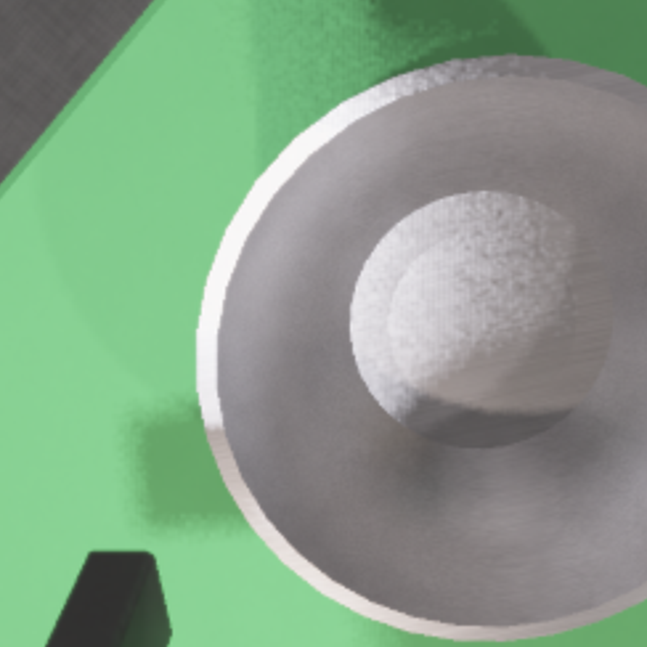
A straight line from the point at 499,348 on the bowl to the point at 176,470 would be 7.3 cm long.
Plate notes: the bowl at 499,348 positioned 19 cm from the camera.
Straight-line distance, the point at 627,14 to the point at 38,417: 14.2 cm.
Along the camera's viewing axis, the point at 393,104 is 14.8 cm out.
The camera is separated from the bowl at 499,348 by 19 cm.
